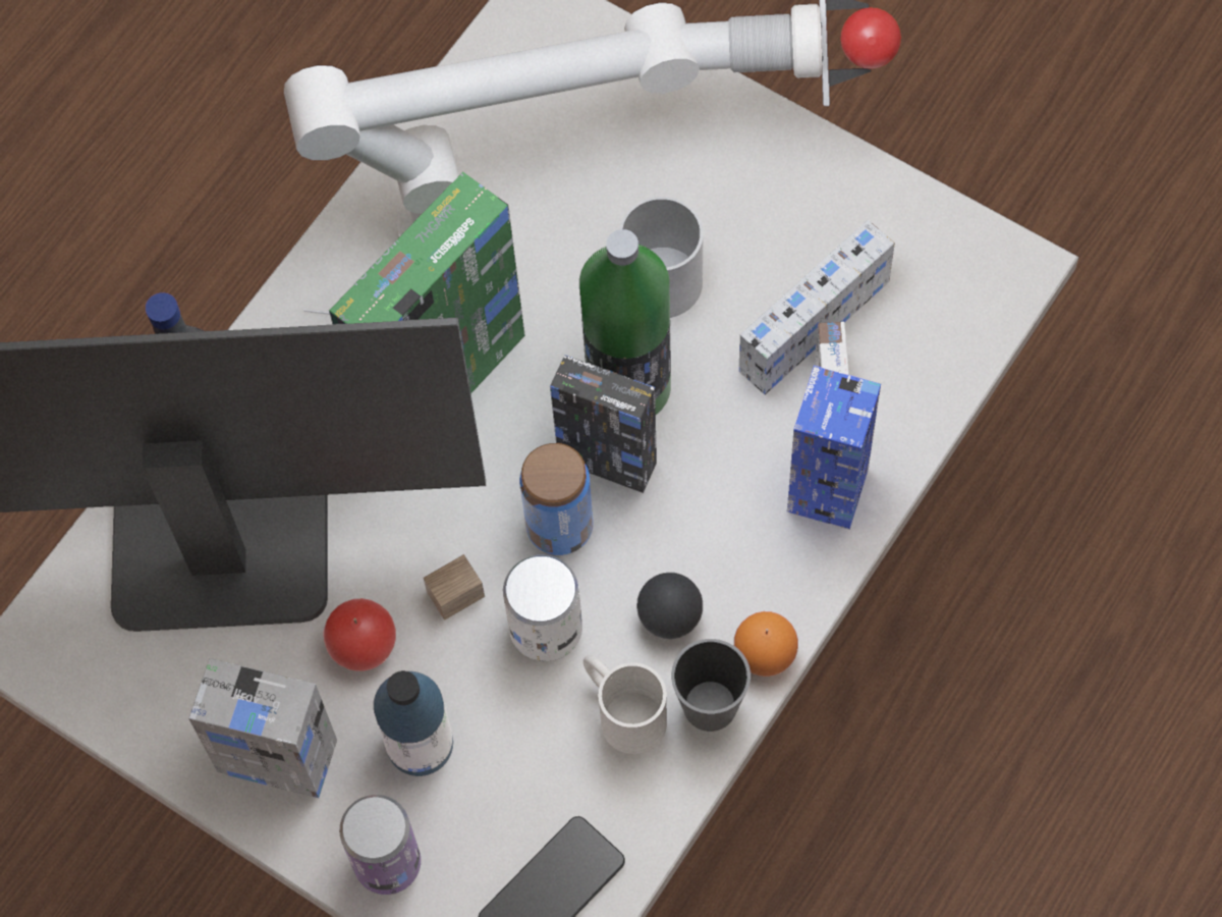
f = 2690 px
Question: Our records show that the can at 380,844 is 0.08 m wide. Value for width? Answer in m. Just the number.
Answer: 0.08

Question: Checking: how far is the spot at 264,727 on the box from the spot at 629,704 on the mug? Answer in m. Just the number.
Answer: 0.48

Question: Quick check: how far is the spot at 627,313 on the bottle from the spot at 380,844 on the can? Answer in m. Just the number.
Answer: 0.69

